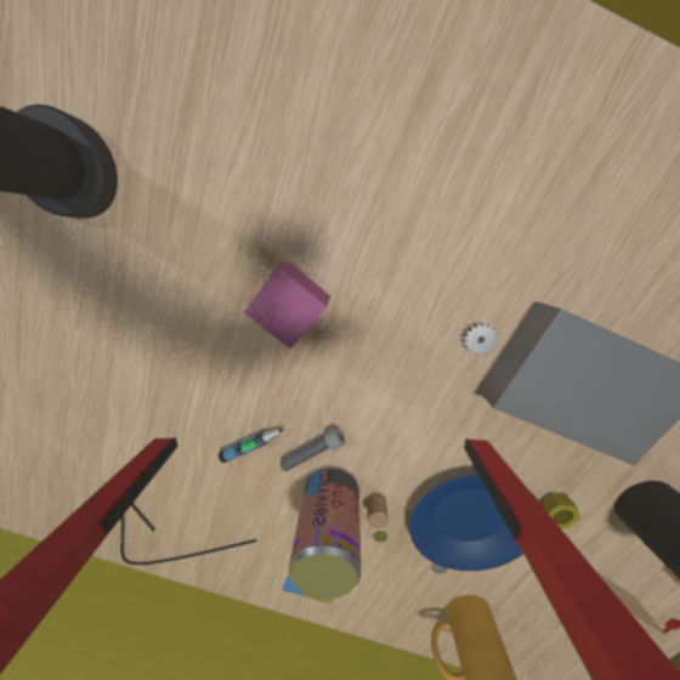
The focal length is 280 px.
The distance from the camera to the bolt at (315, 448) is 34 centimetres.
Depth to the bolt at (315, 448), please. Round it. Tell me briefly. Measured from the camera, the bolt at (315, 448) is 34 centimetres away.
